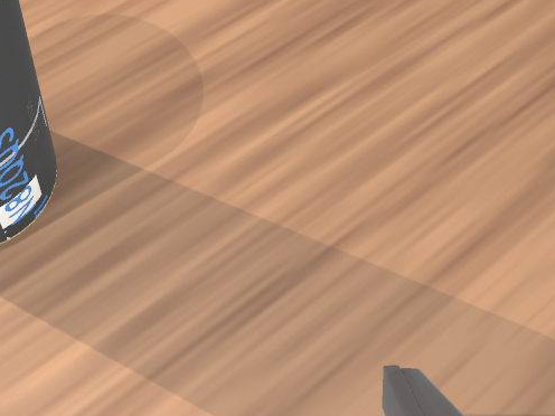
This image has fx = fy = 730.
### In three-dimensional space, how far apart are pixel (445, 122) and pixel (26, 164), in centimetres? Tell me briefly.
Going straight from pixel (445, 122) to pixel (26, 164) covers 14.1 centimeters.

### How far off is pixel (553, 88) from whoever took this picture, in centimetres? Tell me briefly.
Pixel (553, 88) sits 26.7 centimeters from the camera.

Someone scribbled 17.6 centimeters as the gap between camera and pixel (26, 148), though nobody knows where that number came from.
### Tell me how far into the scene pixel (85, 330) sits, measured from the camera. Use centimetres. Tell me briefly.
In camera coordinates, pixel (85, 330) has a depth of 20.1 centimeters.

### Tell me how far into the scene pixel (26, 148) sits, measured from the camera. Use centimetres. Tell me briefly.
Relative to the camera, pixel (26, 148) sits at a depth of 18.3 centimeters.

